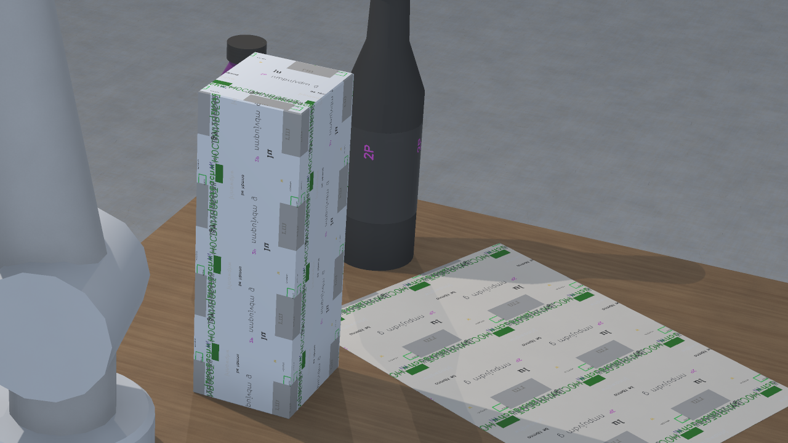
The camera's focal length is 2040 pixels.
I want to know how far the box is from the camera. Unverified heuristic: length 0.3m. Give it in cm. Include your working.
True size: about 23.6 cm
Edges: (258, 410), (277, 57)
Size in the image = sqrt((277 - 258)^2 + (410 - 57)^2) = 354 px
Depth = focal length * true size / size in the image = 2040 * 23.6 / 354 = 136.0 cm
